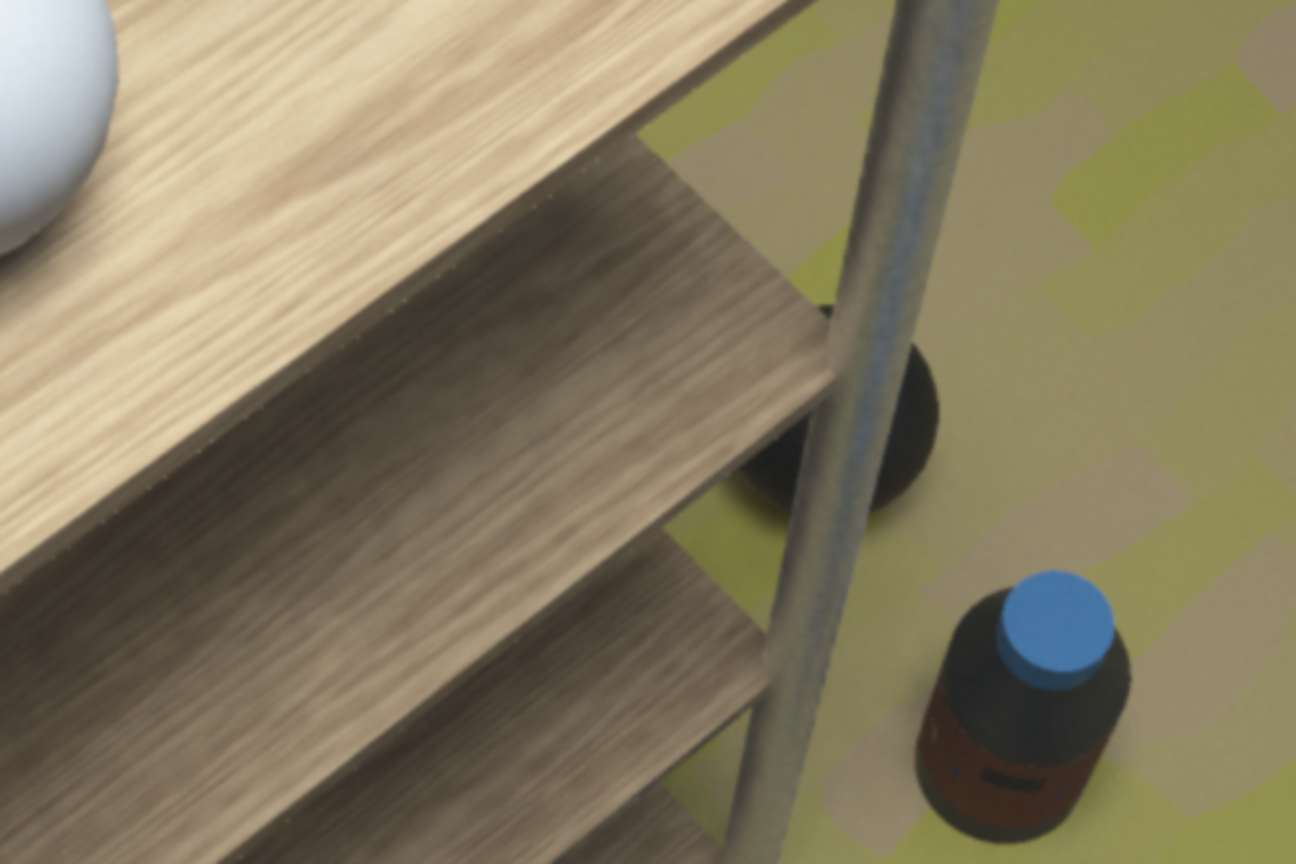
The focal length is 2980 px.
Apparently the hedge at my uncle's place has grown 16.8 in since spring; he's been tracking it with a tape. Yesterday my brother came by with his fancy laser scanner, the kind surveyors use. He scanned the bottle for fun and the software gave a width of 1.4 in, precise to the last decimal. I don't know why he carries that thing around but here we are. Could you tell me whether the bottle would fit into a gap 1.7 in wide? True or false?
true
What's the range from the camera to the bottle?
It's 23.3 in away.
